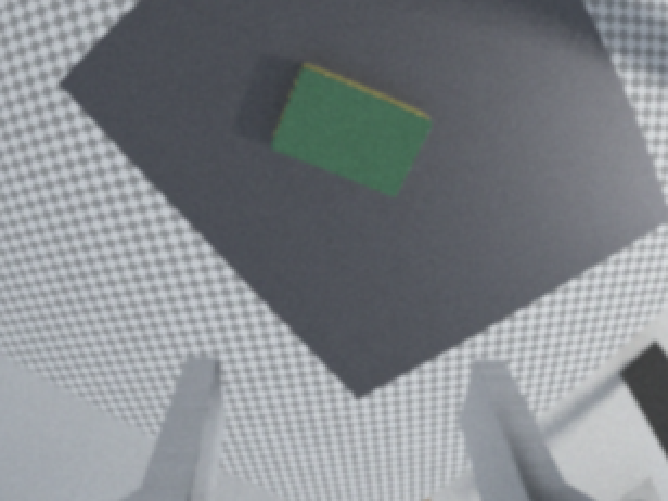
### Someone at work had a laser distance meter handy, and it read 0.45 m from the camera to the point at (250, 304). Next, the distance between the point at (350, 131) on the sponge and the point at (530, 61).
0.144 m

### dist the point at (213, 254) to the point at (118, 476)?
1.791 m

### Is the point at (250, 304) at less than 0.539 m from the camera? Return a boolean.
true

